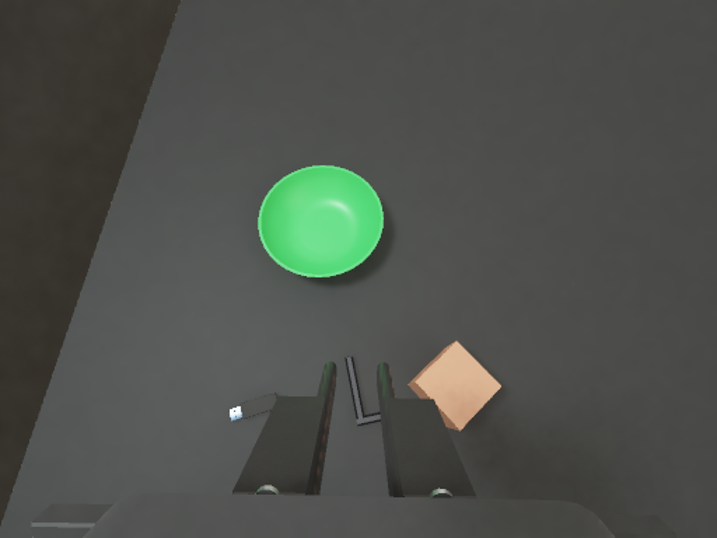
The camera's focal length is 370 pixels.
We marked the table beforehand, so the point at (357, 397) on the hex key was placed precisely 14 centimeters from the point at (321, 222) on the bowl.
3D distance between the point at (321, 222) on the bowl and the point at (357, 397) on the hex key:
14 centimeters.
